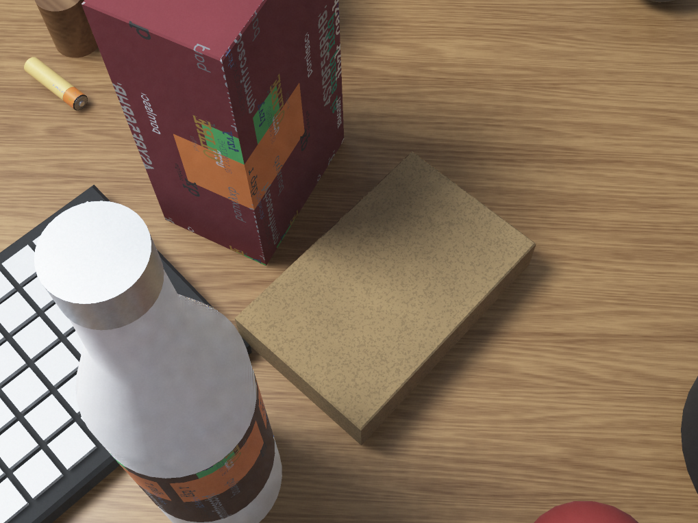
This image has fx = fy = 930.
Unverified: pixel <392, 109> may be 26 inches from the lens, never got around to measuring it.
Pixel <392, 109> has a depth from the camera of 21.4 inches.
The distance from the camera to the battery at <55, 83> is 21.4 inches.
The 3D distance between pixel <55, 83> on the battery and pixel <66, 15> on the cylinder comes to 1.6 inches.
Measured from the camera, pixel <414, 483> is 17.5 inches away.
